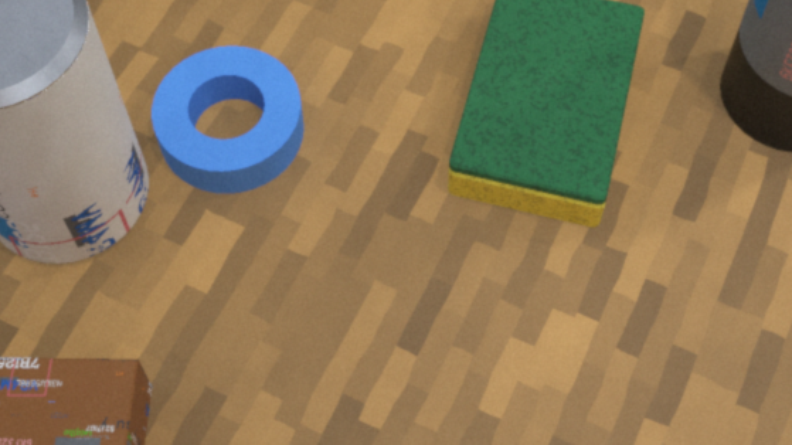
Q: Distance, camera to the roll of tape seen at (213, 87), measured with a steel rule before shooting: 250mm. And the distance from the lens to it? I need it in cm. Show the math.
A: Depth ~ 25.0 cm (as stated)
Answer: 25.0 cm
